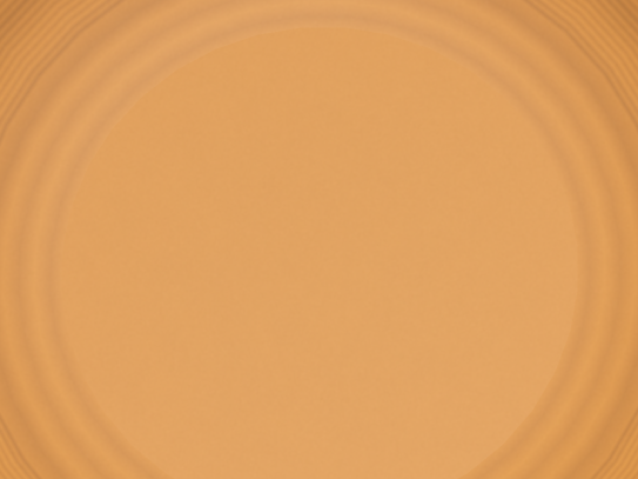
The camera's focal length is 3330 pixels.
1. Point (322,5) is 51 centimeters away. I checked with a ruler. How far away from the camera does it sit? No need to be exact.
51 centimeters
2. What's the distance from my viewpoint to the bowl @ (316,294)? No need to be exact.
50 centimeters
